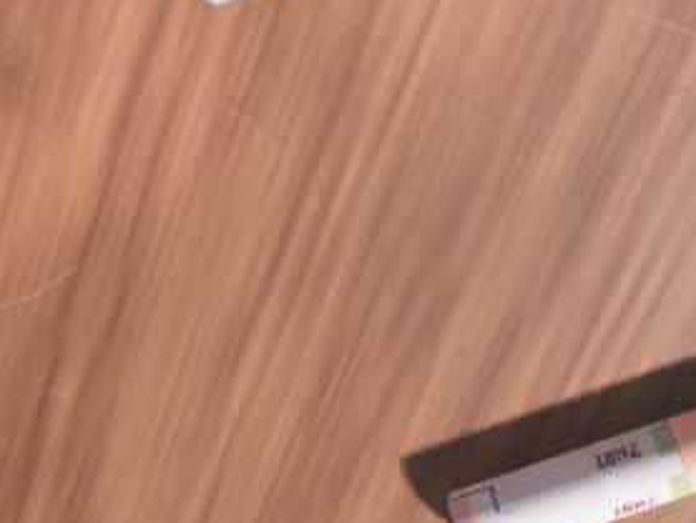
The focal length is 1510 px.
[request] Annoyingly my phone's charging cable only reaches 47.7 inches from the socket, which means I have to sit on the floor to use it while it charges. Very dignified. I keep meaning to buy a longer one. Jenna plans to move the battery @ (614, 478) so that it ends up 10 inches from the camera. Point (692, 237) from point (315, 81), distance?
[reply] 2.1 inches
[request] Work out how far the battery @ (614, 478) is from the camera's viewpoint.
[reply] 7.8 inches
